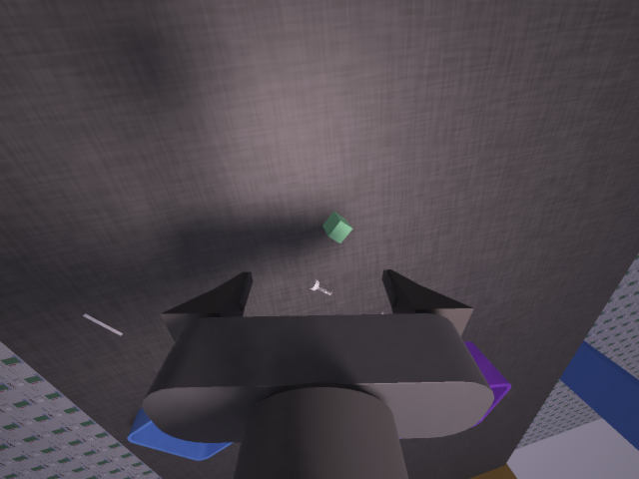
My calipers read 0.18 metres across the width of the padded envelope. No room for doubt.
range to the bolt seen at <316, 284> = 0.308 metres
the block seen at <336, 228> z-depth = 0.259 metres
